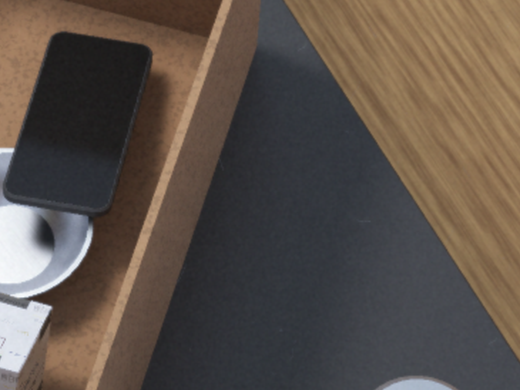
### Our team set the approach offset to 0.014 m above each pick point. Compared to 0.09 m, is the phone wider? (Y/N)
N.

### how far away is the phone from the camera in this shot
Looks like 1.35 m.

